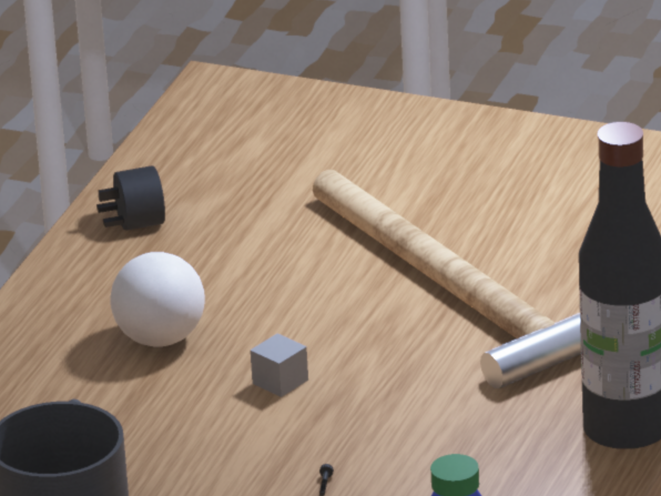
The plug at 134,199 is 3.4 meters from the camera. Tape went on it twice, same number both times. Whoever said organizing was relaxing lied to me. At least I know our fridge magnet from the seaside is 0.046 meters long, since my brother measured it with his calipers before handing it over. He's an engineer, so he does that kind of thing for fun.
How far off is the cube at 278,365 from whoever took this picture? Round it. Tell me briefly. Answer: 3.2 meters.
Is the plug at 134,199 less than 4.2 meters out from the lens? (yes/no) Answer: yes
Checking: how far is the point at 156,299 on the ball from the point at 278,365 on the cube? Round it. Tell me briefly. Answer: 0.1 meters
